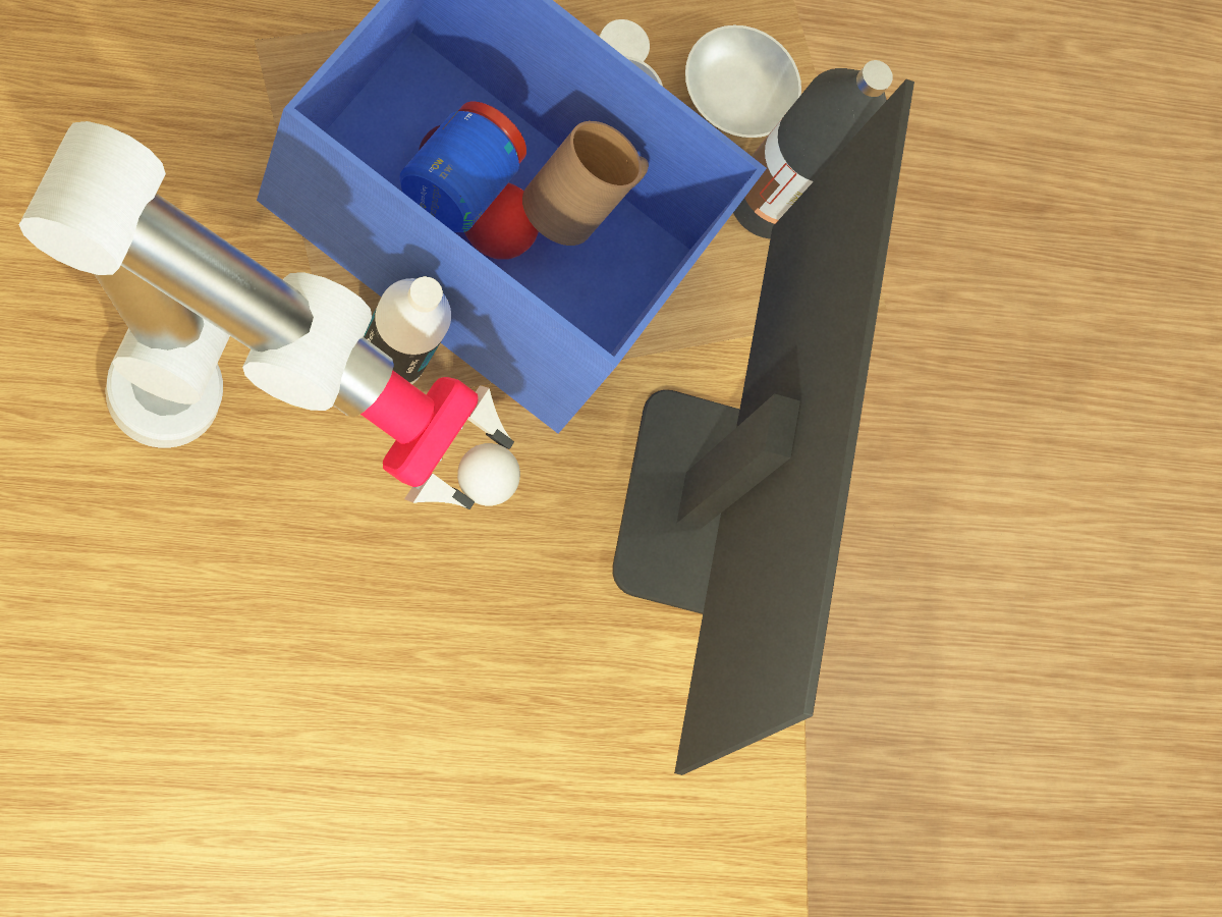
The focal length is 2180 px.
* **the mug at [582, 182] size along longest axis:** 0.13 m
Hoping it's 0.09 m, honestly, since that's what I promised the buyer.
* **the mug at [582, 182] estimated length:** 0.13 m
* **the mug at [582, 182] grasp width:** 0.08 m
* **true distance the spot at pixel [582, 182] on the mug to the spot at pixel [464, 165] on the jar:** 0.11 m
